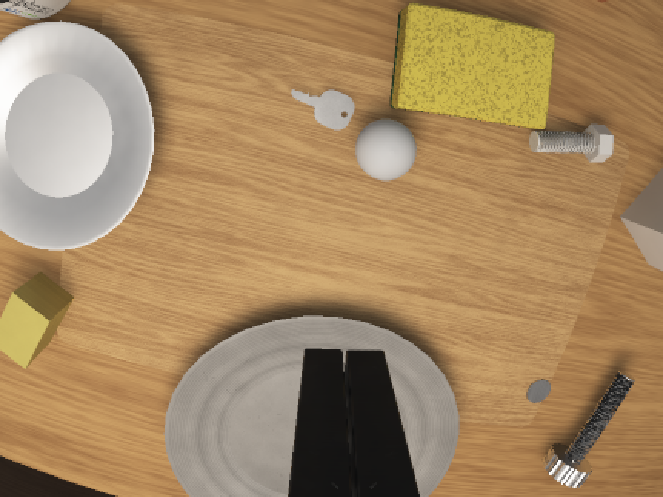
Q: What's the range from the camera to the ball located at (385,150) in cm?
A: 30 cm
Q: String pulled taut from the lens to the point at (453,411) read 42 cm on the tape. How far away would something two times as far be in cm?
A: 84 cm
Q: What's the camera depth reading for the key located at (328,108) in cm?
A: 36 cm
